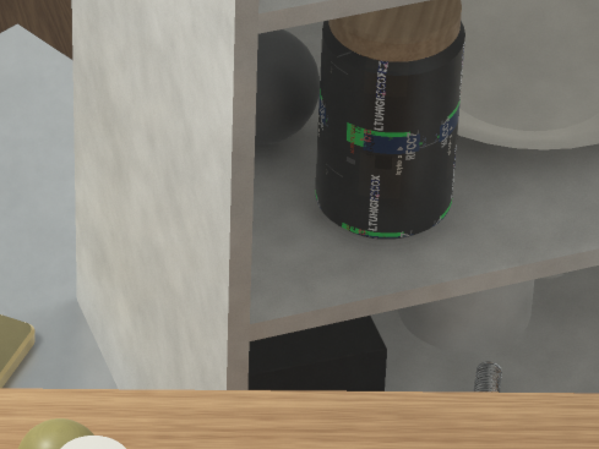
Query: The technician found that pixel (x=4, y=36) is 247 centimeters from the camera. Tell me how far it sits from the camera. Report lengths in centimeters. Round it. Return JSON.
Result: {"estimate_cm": 247}
